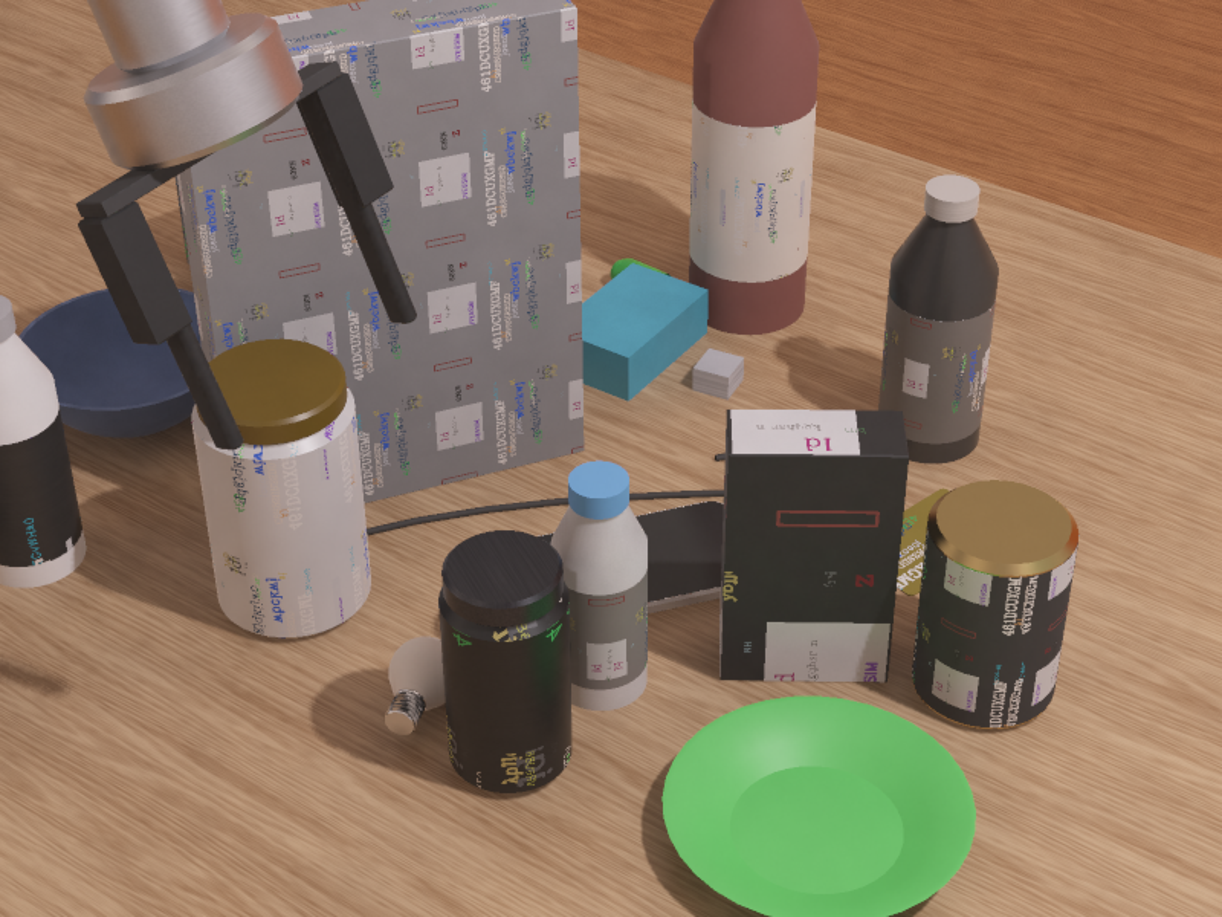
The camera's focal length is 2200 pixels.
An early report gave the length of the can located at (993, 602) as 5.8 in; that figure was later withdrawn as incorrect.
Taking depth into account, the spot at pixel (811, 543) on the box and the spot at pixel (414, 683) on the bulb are 8.4 in apart.
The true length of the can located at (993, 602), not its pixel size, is 5 in.
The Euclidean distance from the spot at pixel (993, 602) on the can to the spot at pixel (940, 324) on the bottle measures 8.9 in.
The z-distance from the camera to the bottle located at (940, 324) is 48.9 in.
